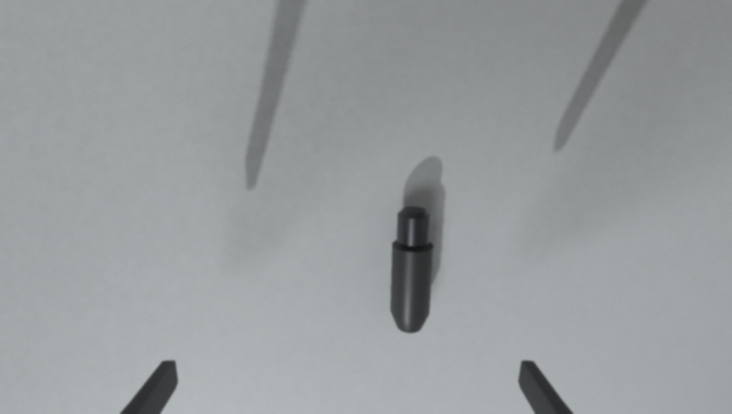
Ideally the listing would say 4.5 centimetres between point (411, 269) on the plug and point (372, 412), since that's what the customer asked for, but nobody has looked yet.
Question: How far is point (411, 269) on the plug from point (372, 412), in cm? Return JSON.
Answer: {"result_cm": 8}

